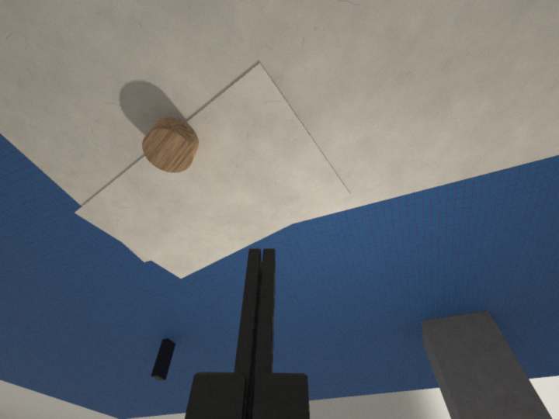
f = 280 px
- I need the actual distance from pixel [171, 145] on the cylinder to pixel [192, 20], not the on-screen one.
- around 12.4 centimeters
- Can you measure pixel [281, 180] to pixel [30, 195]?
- around 176.1 centimeters
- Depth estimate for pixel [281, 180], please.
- around 38 centimeters
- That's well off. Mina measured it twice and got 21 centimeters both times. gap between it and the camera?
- 21 centimeters
